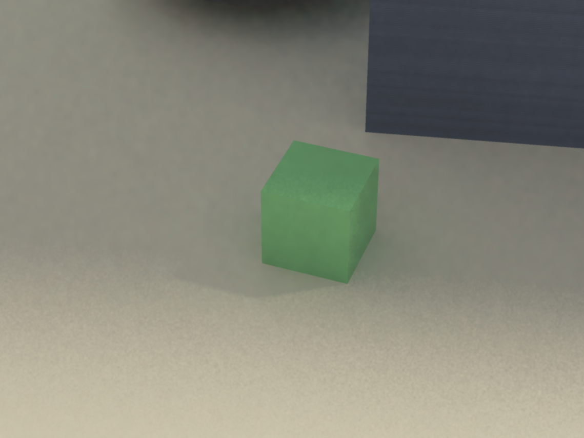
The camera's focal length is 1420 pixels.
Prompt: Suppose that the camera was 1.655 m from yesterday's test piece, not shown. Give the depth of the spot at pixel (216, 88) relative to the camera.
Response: Around 0.503 m.

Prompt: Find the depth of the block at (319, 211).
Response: Around 0.407 m.

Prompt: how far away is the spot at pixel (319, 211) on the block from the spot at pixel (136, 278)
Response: Around 0.06 m.

